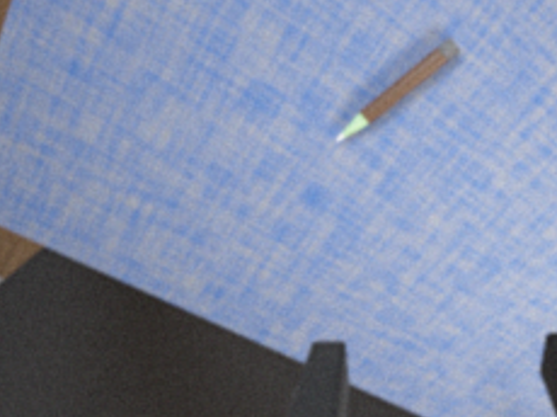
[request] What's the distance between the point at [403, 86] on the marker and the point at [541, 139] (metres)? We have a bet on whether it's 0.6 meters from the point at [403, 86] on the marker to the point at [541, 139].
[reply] 0.11 meters.
